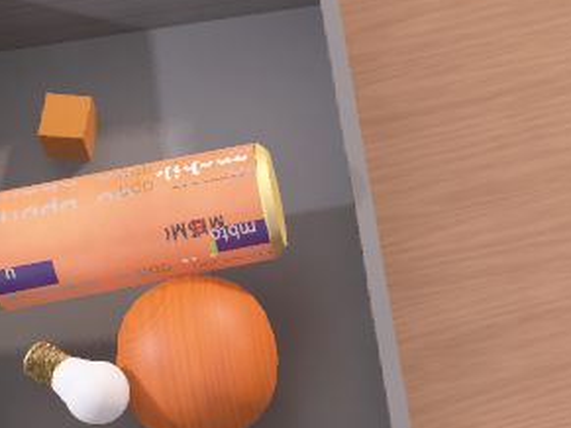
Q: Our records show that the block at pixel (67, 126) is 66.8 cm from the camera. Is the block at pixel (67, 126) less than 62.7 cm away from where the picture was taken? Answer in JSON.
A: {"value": false}
